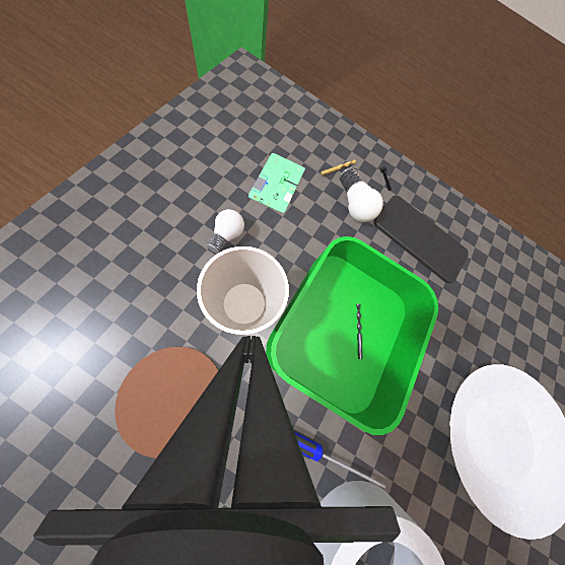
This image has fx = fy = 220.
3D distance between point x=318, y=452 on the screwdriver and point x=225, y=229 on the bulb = 9.8 inches.
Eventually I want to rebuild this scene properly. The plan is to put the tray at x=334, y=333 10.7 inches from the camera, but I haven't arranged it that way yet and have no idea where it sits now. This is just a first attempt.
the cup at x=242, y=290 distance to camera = 10 inches.
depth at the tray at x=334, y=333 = 10.2 inches.
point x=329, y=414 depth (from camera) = 9.4 inches.
